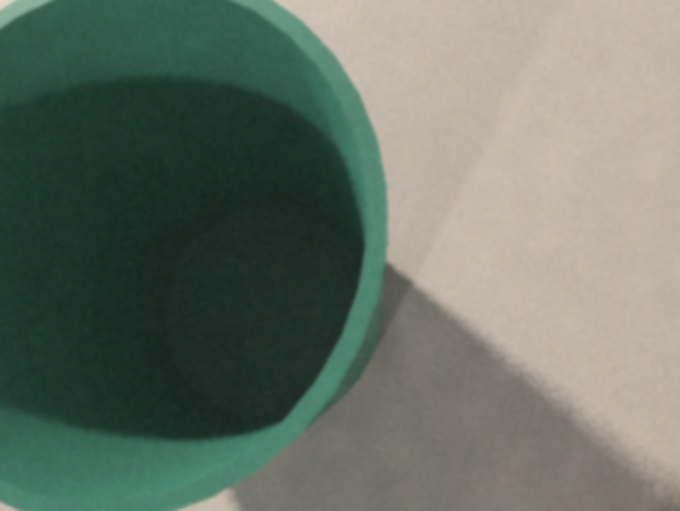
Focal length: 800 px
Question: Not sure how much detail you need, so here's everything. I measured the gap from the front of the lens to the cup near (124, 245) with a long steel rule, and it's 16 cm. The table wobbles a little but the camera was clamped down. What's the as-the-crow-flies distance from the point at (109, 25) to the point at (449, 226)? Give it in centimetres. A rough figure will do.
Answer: 8 cm

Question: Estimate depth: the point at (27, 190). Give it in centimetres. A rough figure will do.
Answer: 13 cm

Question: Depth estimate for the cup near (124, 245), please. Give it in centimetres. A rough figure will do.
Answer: 16 cm

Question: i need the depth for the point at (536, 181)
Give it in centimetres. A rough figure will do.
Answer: 17 cm

